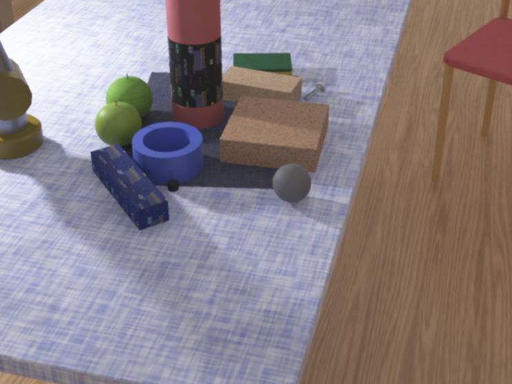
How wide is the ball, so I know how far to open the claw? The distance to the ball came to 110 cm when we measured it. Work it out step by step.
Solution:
Depth ≈ 110.0 cm (from the question)
Edge pixels: (272, 183), (310, 183)
Span in pixels = 310 - 272 = 38 px
Focal length ≈ 830 px
True span = depth * span in pixels / focal length = 110.0 * 38 / 830 = 5.0 cm
